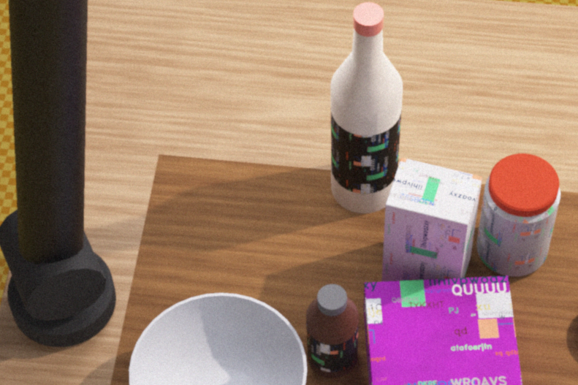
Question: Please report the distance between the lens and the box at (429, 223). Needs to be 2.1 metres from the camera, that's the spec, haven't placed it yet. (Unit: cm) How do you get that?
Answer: Real span: about 9.2 cm
Edge pixels: (385, 218), (473, 231)
Apparent span = sqrt((473 - 385)^2 + (231 - 218)^2) = 89 px
Focal length: about 1530 px
Depth = focal length * real span / apparent span = 1530 * 9.2 / 89 = 158.2 cm
